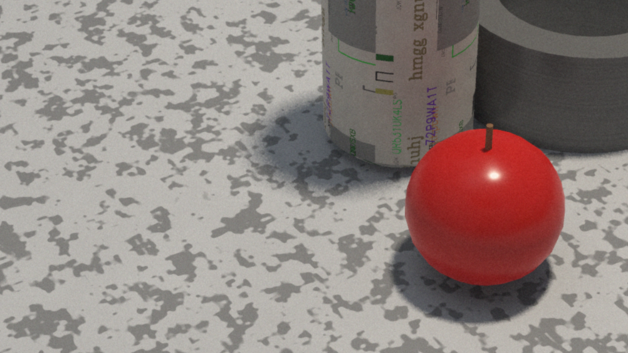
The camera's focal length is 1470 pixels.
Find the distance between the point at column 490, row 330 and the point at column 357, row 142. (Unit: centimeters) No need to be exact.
11 cm.

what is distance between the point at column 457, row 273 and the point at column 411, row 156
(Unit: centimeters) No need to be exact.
8 cm.

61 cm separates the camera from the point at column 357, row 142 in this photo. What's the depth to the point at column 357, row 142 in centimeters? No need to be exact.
61 cm.

